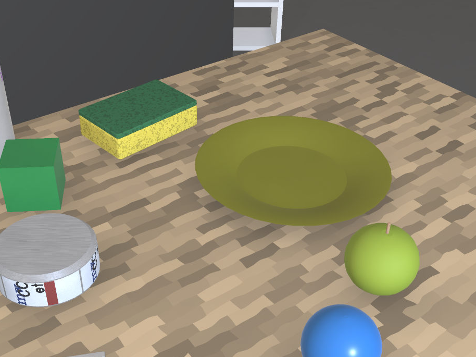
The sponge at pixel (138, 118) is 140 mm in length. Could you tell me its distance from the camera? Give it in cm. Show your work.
Physical size = 14.0 cm (from the question)
Endpoints: (88, 138), (192, 98)
Size in the image = √((192 − 88)² + (138 − 98)²) = 111 px
Focal length ≈ 650 px
Distance = focal length × physical size ÷ size in the image = 650 × 14.0 ÷ 111 = 82.0 cm
